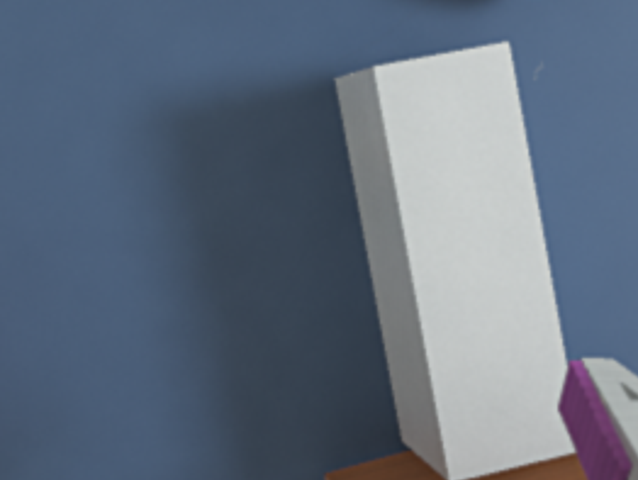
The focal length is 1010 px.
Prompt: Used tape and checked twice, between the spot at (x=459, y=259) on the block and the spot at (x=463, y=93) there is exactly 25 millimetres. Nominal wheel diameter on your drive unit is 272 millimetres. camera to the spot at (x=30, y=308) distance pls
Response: It's 163 millimetres away.

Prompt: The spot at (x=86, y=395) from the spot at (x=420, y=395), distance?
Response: I get 54 millimetres.

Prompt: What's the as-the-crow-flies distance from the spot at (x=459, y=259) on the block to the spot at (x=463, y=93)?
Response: From what you told me, 25 millimetres.

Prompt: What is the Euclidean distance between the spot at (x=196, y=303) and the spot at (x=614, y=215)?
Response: It comes to 77 millimetres.

